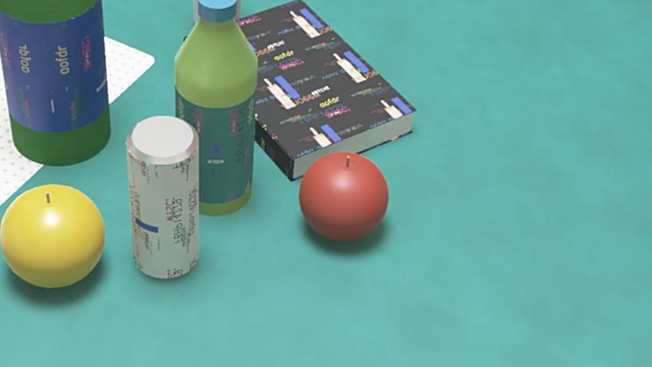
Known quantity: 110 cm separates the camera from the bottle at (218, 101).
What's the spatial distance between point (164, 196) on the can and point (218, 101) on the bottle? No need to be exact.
11 cm.
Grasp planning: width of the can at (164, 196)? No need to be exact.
6 cm.
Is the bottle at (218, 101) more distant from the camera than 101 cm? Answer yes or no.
Yes.
